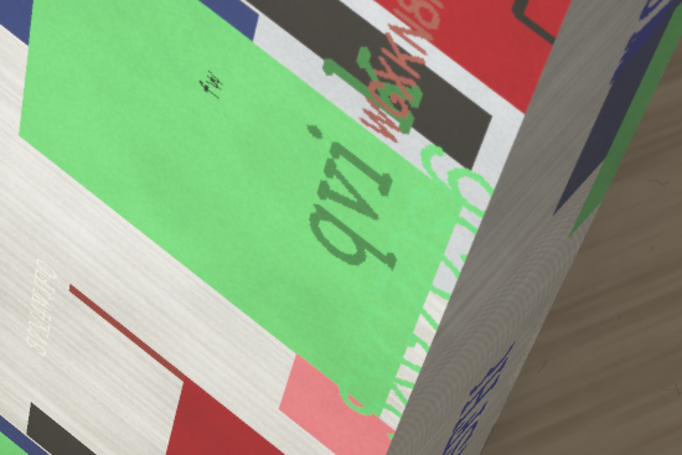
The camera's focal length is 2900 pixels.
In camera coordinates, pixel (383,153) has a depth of 0.402 m.
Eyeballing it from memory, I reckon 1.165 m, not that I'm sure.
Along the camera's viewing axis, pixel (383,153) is 0.402 m out.
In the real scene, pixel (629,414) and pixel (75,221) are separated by 0.175 m, point to point.
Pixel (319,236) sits 0.43 m from the camera.
